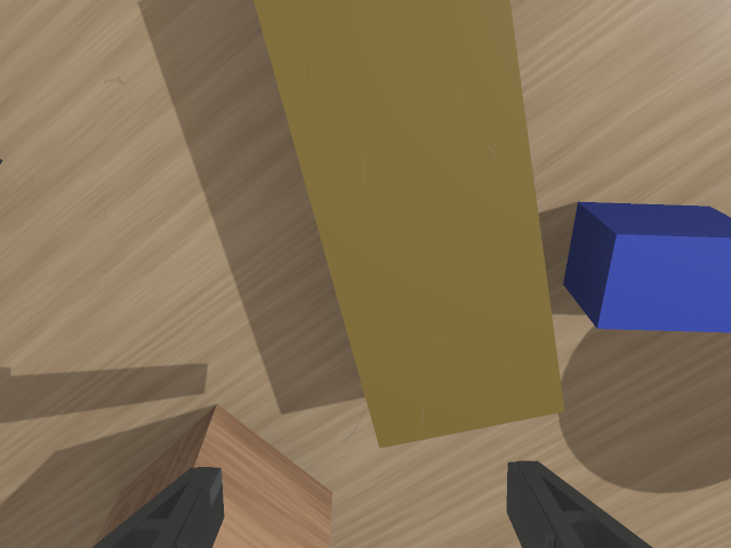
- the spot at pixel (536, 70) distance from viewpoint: 0.181 m.
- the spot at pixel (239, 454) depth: 0.215 m.
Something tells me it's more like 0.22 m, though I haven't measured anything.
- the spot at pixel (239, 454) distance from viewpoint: 0.215 m.
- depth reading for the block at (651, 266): 0.171 m.
